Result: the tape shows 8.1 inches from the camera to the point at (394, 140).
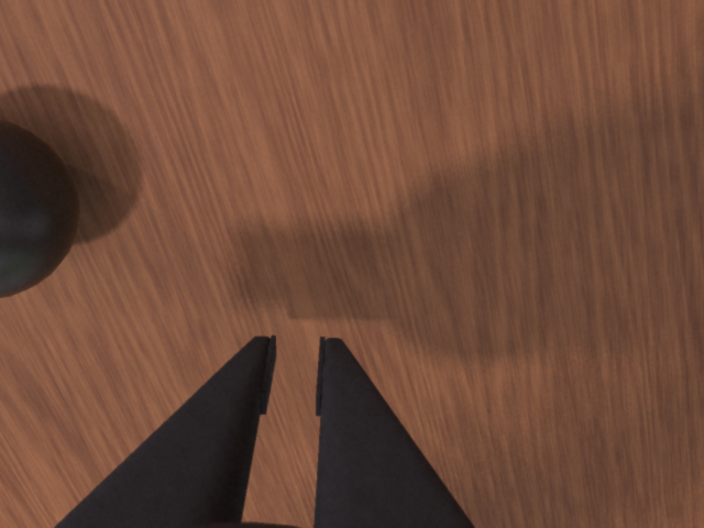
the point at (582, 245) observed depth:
8.7 inches
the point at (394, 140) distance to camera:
8.1 inches
